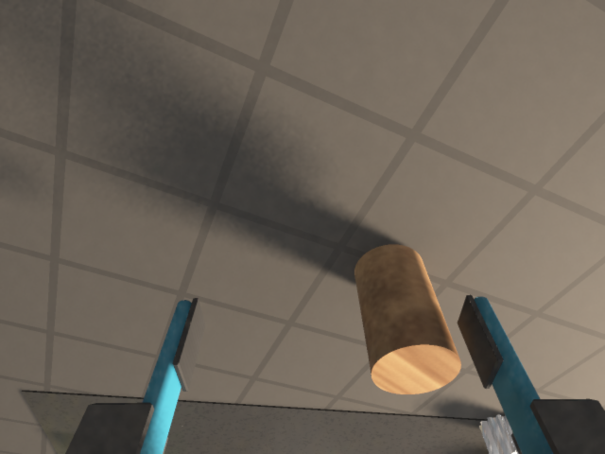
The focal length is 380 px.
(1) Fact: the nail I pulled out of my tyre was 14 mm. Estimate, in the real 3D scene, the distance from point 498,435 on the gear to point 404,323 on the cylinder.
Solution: Approx. 161 mm
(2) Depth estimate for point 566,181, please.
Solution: Approx. 129 mm
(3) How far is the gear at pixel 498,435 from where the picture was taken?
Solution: Approx. 220 mm
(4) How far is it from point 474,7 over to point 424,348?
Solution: Approx. 93 mm
